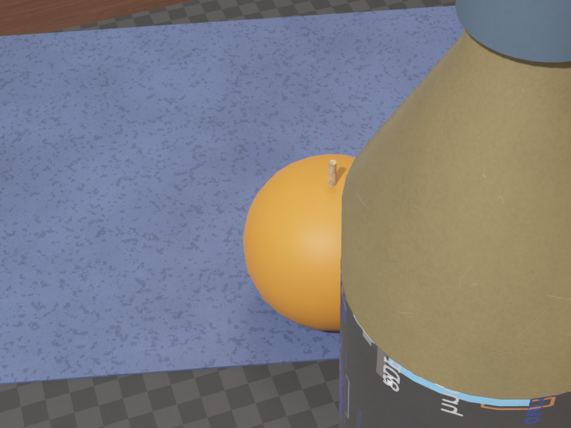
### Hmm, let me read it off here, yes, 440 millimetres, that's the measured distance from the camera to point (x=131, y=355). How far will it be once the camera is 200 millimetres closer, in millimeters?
240

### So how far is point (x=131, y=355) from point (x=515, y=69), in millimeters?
269

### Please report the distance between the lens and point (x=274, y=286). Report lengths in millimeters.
412

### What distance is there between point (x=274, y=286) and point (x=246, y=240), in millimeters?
25

